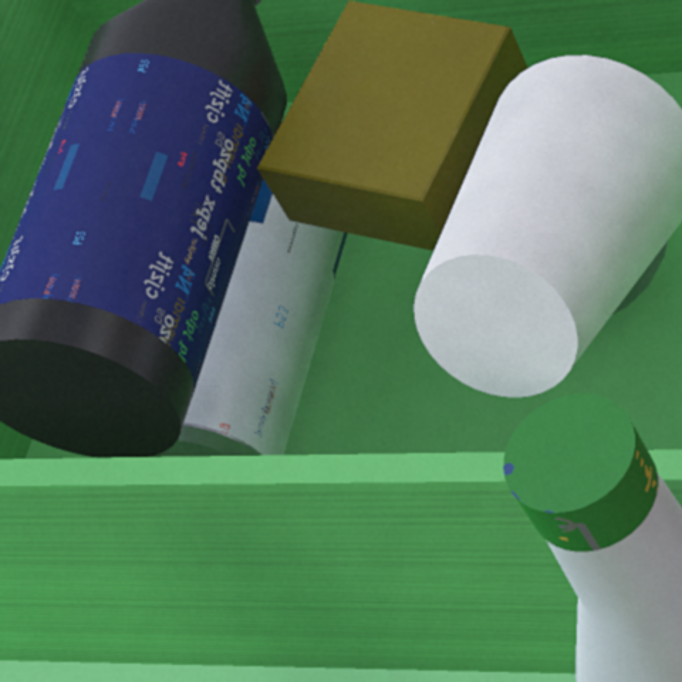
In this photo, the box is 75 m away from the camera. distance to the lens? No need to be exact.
75 m can't be right. It looks like about 75 cm.
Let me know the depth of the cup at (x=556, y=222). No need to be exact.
66 cm.
